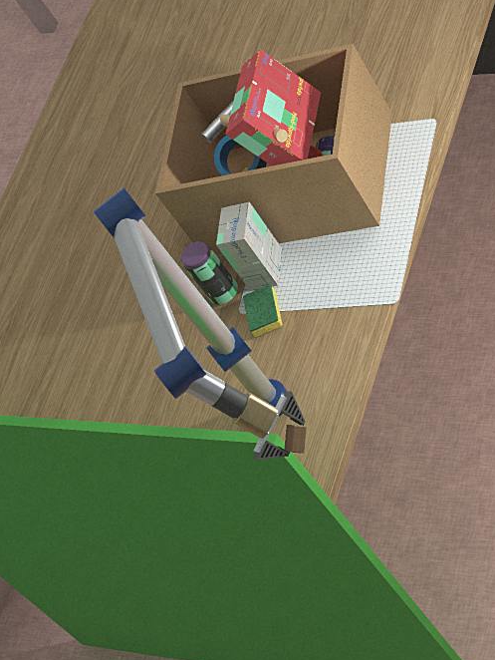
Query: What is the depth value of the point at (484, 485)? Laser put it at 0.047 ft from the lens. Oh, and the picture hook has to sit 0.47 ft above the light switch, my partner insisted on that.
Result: It looks closer to 13.2 ft, so I'd double-check that 0.047 ft.
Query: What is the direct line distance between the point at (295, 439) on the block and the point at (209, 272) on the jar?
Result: 2.4 ft
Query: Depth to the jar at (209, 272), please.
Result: 11 ft
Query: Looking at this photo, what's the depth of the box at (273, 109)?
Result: 10.8 ft
